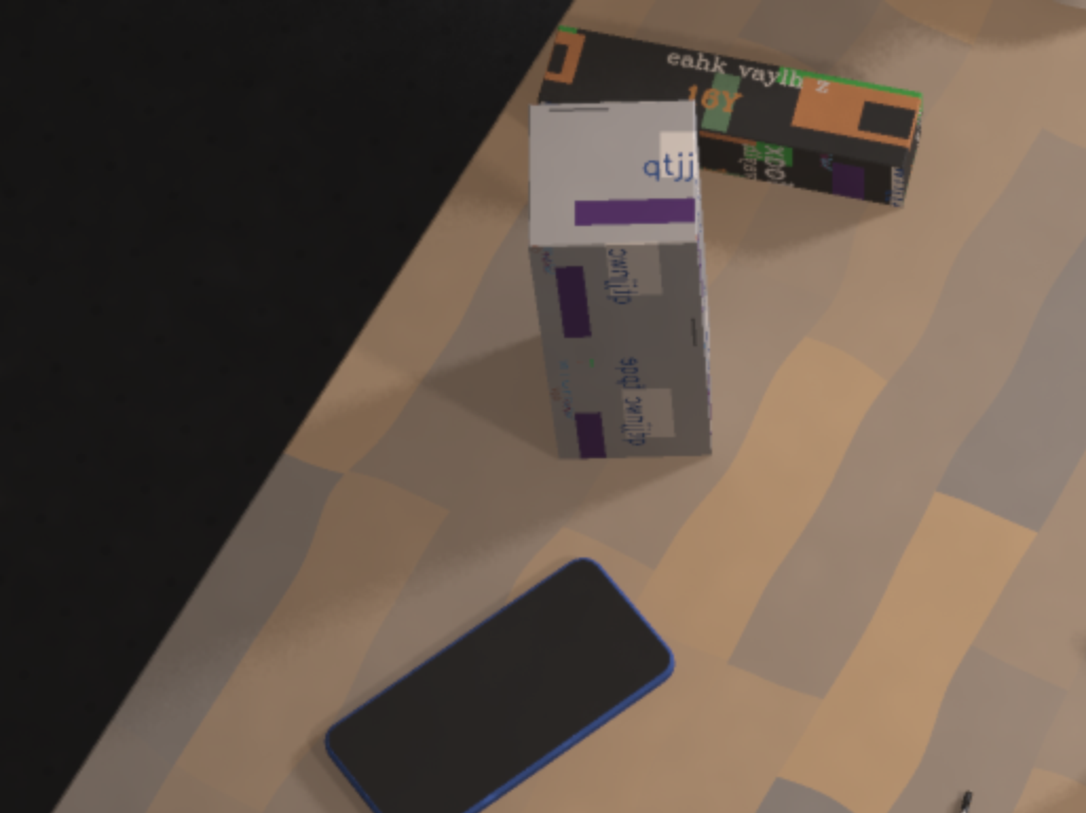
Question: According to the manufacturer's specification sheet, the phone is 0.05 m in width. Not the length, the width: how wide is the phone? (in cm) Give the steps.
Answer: True span ~ 5.0 cm (from the question)
So the width is 5.0 cm.
